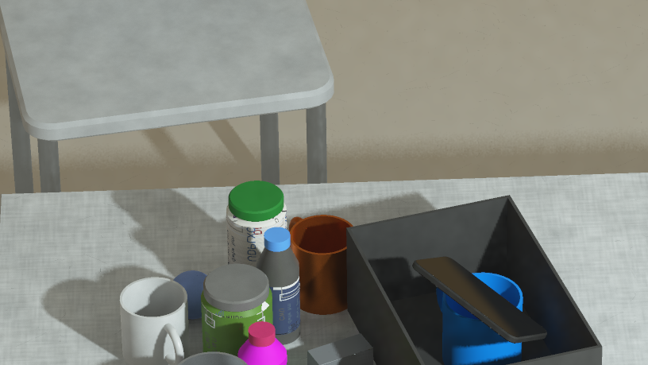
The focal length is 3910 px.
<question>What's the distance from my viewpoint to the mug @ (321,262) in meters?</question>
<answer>4.52 m.</answer>
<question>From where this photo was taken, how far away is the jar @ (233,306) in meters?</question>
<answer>4.41 m.</answer>
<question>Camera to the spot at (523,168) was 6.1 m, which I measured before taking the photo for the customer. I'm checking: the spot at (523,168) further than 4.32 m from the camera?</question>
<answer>Yes.</answer>
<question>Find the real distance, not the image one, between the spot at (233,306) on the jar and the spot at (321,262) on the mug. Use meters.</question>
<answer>0.16 m.</answer>
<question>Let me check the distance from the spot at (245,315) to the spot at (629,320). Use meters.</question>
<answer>0.47 m.</answer>
